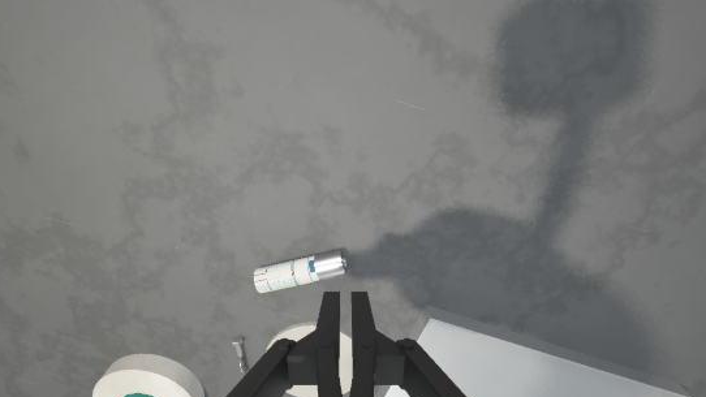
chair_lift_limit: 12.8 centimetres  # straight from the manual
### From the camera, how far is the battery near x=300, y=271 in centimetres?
24.4 centimetres.

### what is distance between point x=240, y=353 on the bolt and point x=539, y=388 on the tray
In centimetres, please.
25.9 centimetres.

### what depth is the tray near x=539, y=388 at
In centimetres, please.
30.5 centimetres.

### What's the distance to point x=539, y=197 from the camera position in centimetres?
24.3 centimetres.

